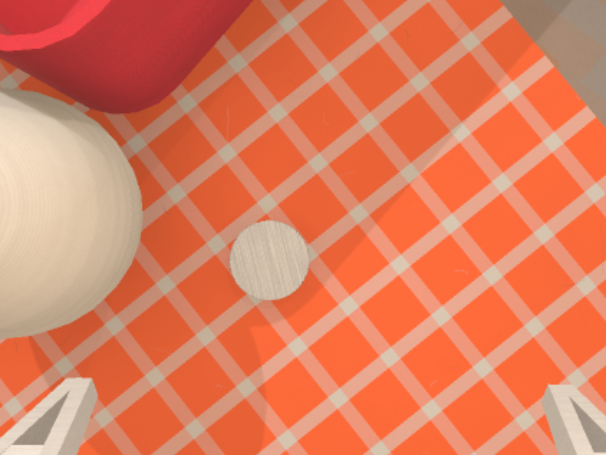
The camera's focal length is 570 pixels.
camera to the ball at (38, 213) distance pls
13.1 cm.
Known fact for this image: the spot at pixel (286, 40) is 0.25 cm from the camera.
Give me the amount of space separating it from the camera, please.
About 19 cm, going by the photo. Is 0.25 cm a typo?
